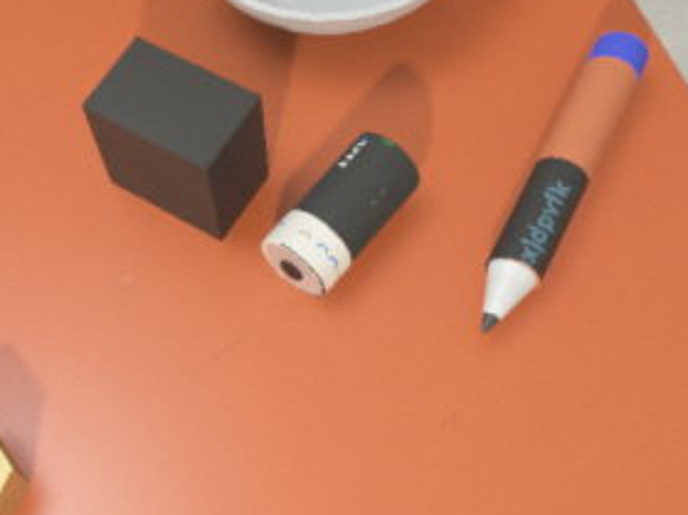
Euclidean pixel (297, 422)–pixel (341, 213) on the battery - 7 centimetres.
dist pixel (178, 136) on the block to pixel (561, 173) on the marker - 12 centimetres.
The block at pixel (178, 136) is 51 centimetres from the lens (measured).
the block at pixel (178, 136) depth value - 51 centimetres.
